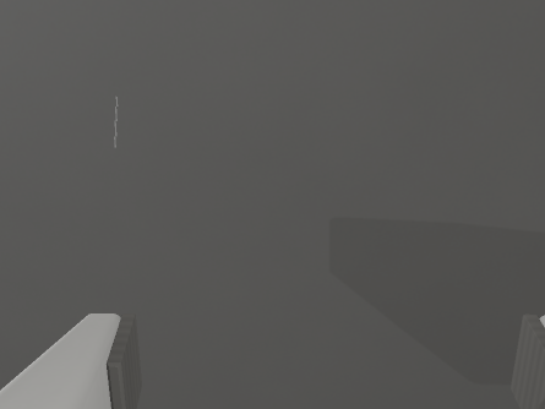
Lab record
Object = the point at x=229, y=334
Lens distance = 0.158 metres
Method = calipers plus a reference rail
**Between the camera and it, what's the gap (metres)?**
0.158 metres.

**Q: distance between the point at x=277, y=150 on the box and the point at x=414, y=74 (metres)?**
Approximately 0.028 metres.

